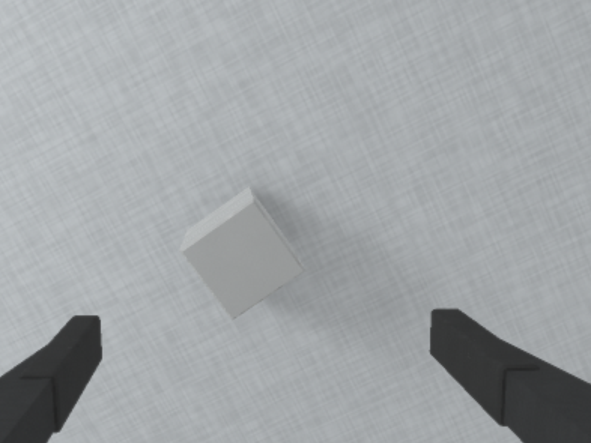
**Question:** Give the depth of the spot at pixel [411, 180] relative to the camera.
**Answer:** Depth: 25 cm.

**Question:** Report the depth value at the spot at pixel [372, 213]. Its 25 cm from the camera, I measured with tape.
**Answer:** That's 25 cm.

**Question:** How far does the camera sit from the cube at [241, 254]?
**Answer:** That's 19.8 cm.

